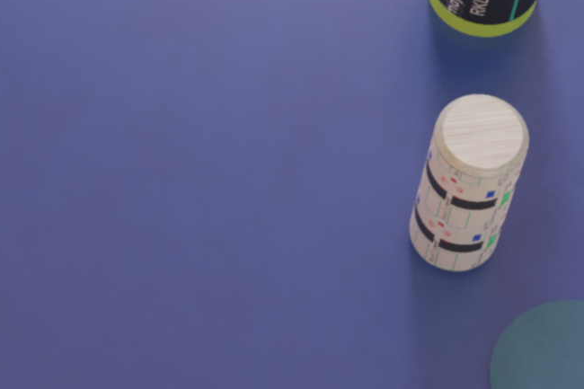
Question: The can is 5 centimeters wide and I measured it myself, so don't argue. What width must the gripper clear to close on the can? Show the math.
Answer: True span = 5.0 cm (from the question)
So the width is 5.0 cm.
